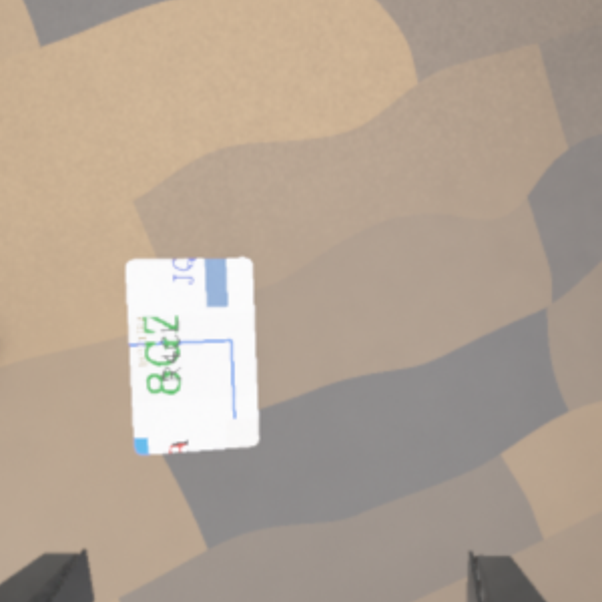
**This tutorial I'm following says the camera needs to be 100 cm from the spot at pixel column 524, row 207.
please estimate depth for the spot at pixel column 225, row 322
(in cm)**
About 31.9 centimeters.

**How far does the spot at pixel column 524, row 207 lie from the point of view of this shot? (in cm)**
Looks like 33.6 centimeters.

